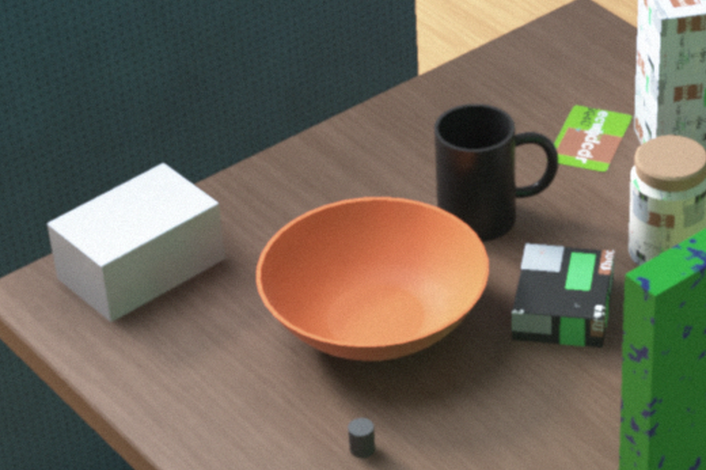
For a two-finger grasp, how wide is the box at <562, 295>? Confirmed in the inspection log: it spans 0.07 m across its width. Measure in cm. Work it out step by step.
Real size = 7.0 cm, as given
No estimate is needed, so the answer is 7.0 cm.
